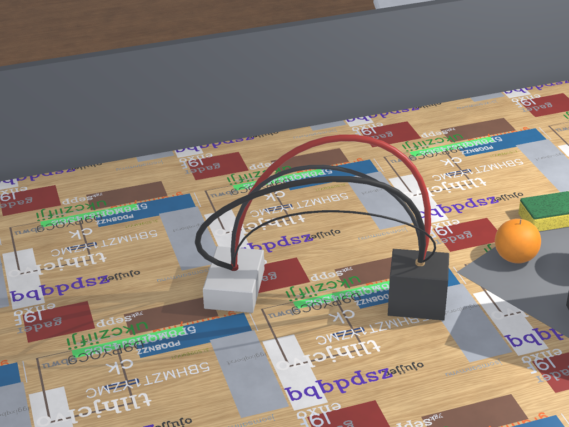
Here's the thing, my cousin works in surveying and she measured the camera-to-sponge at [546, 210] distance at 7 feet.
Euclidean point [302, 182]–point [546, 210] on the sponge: 2 feet.
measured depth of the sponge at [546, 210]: 7 feet.
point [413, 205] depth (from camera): 6 feet.
